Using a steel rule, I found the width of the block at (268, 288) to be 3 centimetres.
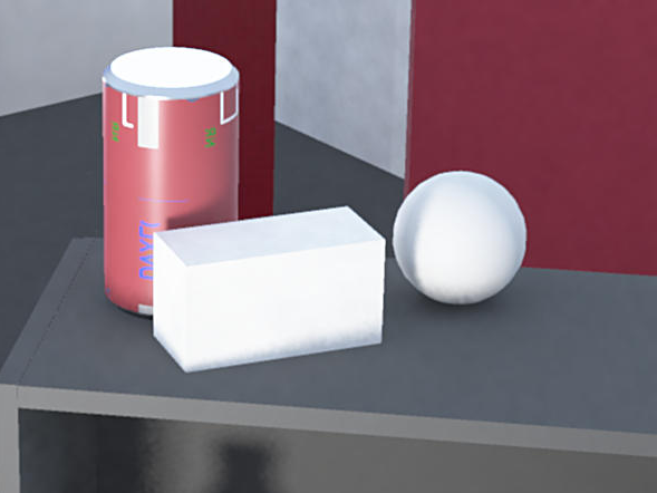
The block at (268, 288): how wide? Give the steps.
True span = 3.0 cm (from the question)
So the width is 3.0 cm.
